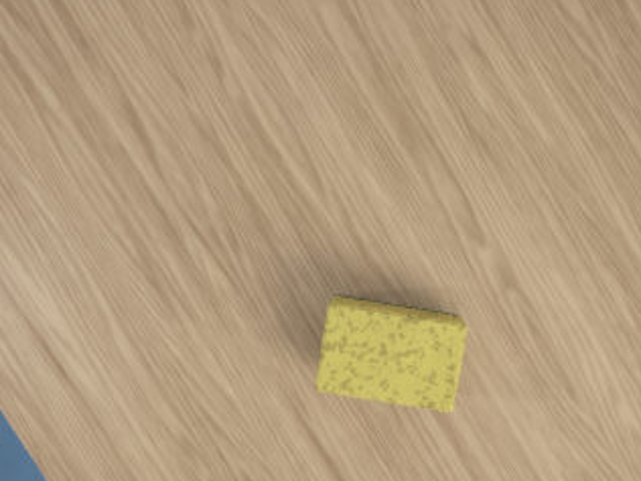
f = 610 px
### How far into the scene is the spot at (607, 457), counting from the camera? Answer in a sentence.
The distance between the lens and the spot at (607, 457) is 39.5 cm.

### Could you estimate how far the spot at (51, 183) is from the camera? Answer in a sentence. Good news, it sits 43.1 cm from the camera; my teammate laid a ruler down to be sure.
The z-distance from the camera to the spot at (51, 183) is 43.1 cm.

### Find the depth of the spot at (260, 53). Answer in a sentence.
The camera is separated from the spot at (260, 53) by 41.3 cm.

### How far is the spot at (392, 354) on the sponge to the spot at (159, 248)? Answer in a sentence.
A straight line from the spot at (392, 354) on the sponge to the spot at (159, 248) would be 17.2 cm long.

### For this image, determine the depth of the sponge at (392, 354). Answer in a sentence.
Measured from the camera, the sponge at (392, 354) is 36.9 cm away.

